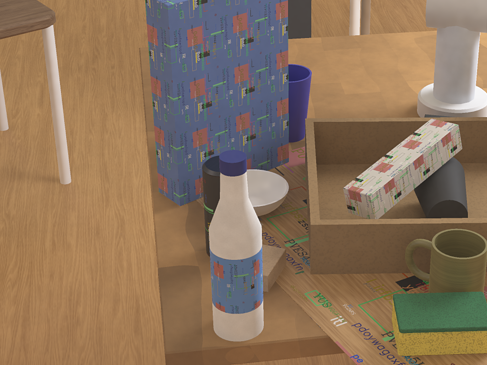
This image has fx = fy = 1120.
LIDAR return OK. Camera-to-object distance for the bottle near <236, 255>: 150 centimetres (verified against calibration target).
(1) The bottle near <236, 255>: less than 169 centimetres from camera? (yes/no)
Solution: Yes
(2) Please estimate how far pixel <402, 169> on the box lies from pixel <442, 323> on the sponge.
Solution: Around 31 centimetres
